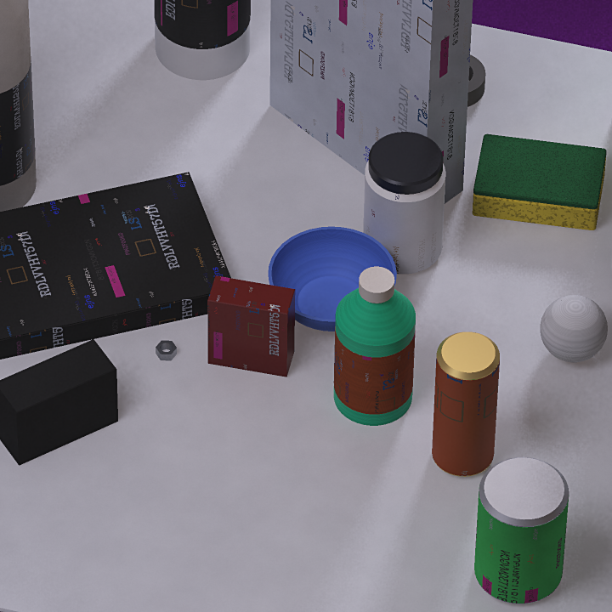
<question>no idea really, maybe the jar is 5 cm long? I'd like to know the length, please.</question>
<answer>The true length of the jar, not its pixel size, is 13 cm.</answer>
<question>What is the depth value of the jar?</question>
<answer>The depth of the jar is 413 cm.</answer>
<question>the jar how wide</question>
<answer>The jar has a width of 7 cm.</answer>
